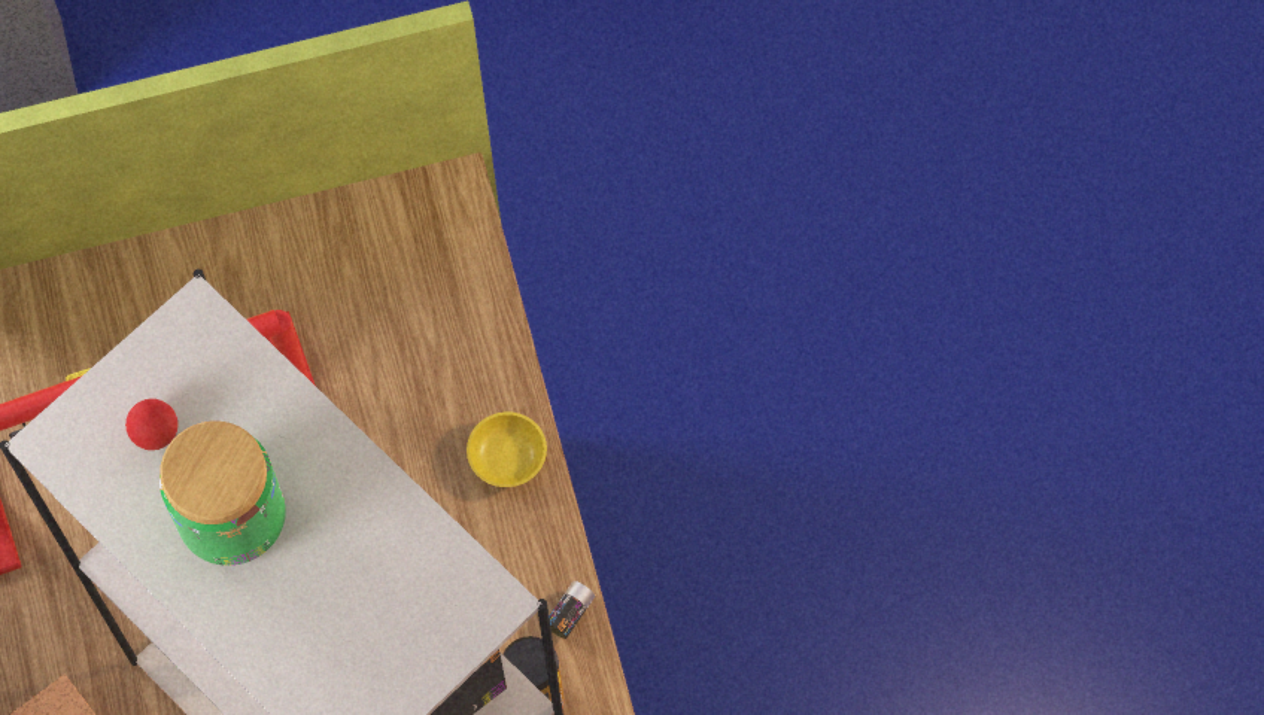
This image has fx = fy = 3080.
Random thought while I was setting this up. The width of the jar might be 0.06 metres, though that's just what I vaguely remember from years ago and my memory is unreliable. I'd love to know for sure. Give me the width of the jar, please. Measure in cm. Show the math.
Depth ~ 226.1 cm
Edges: (172, 516), (273, 469)
Size in the image = sqrt((273 - 172)**2 + (516 - 469)**2) = 111 px
Physical size = depth * size in the image / focal length = 226.1 * 111 / 3080 = 8.1 cm
